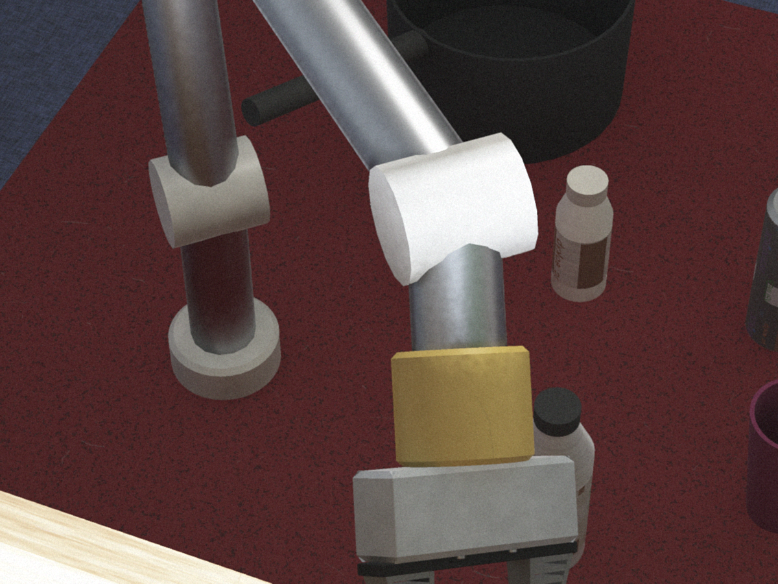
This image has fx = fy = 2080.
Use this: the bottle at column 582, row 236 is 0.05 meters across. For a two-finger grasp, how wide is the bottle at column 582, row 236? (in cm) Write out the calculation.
Real span ≈ 5.0 cm, as given
No estimate is needed, so the answer is 5.0 cm.
